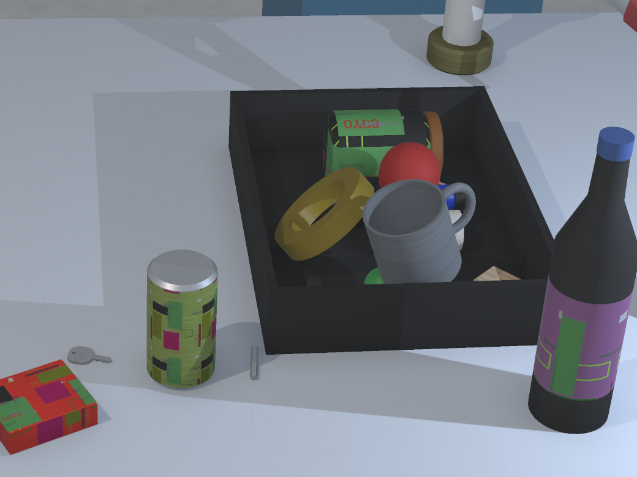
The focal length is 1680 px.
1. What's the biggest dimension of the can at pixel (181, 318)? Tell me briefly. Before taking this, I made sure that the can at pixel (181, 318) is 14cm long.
The span of the can at pixel (181, 318) along its longest direction is 14cm.
